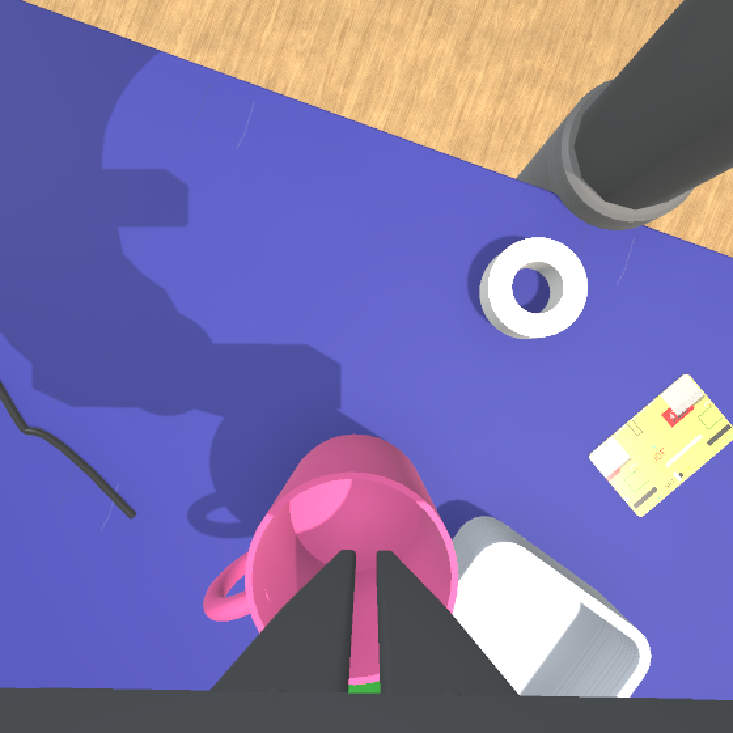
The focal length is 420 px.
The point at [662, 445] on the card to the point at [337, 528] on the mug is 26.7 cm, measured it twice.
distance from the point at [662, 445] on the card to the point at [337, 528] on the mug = 26.7 cm
